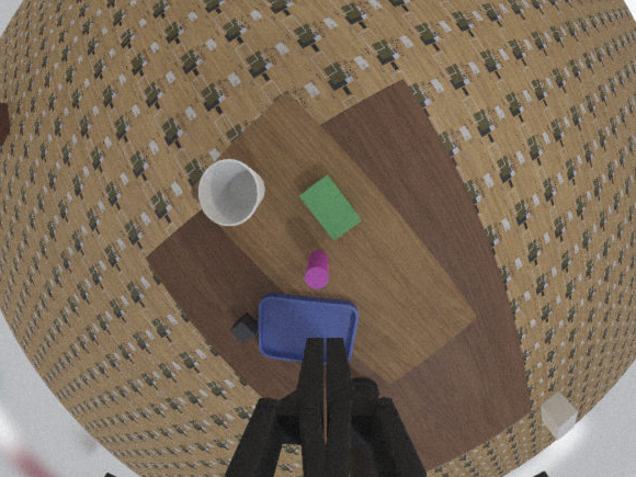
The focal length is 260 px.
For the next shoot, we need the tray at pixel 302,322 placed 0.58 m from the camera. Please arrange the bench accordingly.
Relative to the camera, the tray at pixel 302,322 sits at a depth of 0.477 m.
